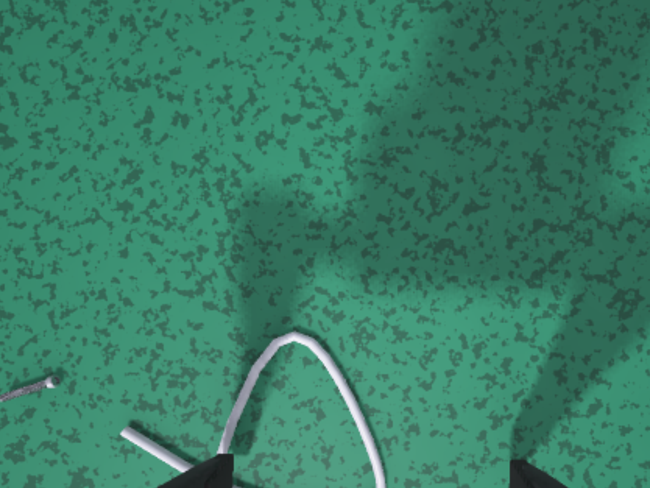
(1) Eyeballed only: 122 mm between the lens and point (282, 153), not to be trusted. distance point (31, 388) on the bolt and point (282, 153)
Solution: approx 126 mm
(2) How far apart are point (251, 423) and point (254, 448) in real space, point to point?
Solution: Close to 9 mm.
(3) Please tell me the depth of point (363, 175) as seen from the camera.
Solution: 147 mm, roughly.
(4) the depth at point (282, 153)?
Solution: 152 mm or so.
